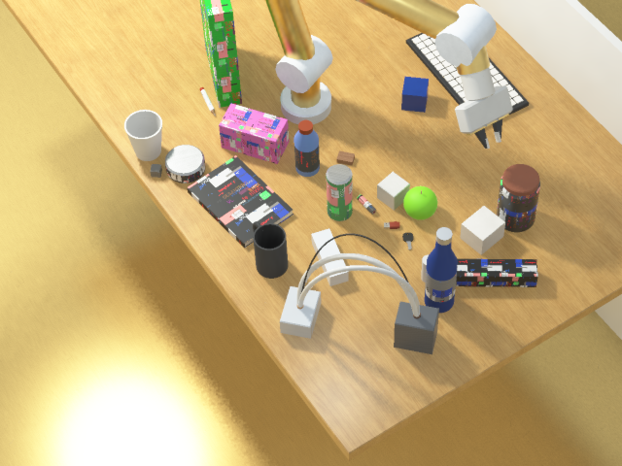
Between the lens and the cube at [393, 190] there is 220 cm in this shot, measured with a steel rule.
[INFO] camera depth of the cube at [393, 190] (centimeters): 220
